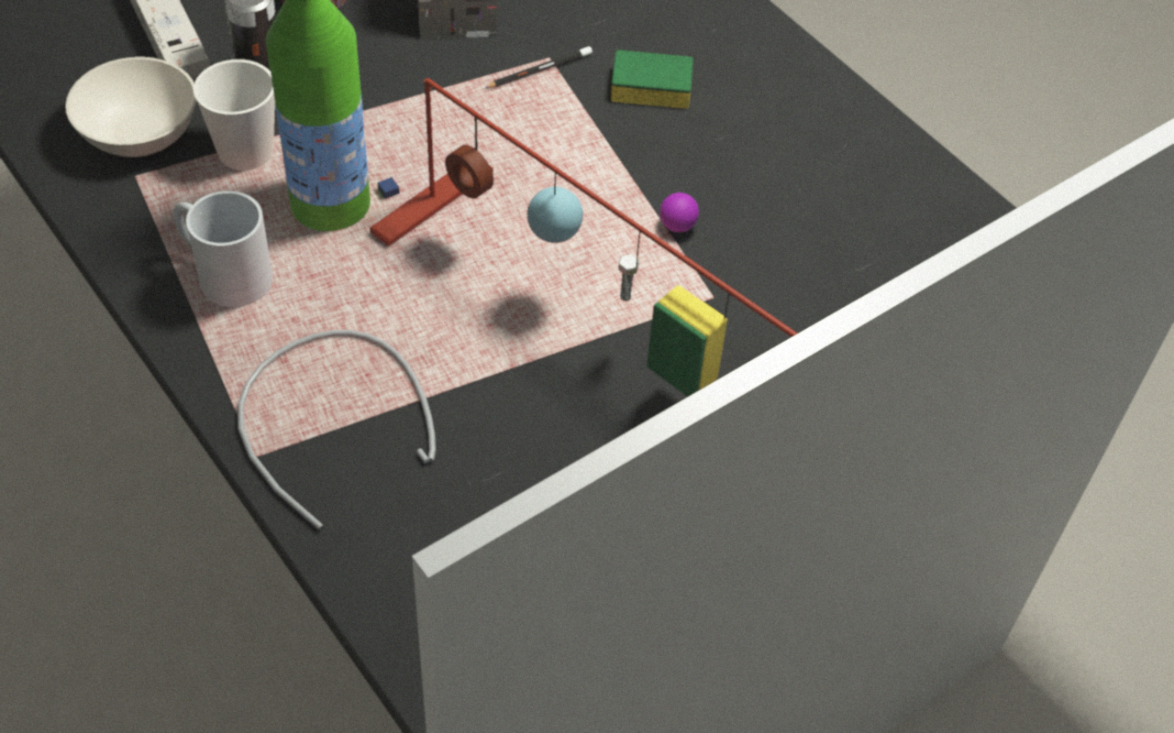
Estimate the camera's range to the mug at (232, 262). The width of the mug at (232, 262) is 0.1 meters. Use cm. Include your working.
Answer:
Actual size = 10.0 cm (your figure)
Opposite edges: (194, 259), (265, 239)
Size in the image = sqrt((265 - 194)^2 + (259 - 239)^2) = 74 px
Focal length ≈ 1580 px
Depth = focal length * actual size / size in the image = 1580 * 10.0 / 74 = 213.5 cm
